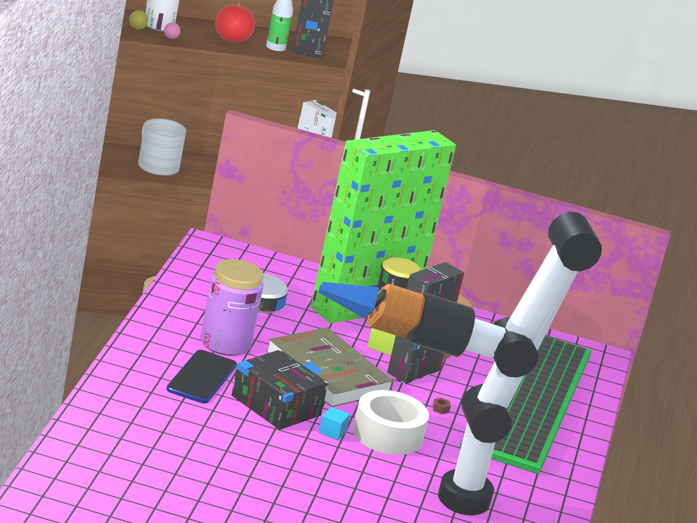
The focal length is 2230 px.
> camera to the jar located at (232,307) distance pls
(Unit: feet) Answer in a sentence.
The depth is 11.6 ft.
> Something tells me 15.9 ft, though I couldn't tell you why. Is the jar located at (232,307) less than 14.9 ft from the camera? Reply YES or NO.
YES
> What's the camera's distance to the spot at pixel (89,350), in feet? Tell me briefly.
15.5 ft from the camera.
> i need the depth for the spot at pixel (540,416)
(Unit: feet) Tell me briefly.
11.7 ft, roughly.
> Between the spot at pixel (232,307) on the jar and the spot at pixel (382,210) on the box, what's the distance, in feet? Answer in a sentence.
They're about 1.1 ft apart.
